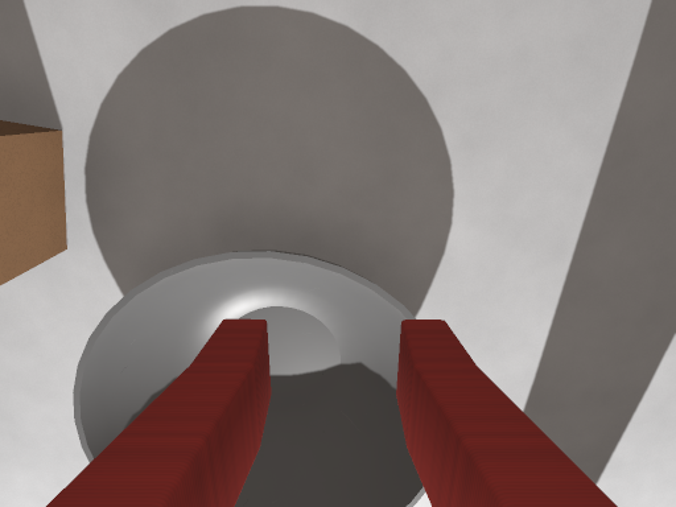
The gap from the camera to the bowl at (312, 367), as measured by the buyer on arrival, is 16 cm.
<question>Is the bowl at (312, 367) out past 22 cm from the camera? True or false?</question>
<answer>False</answer>
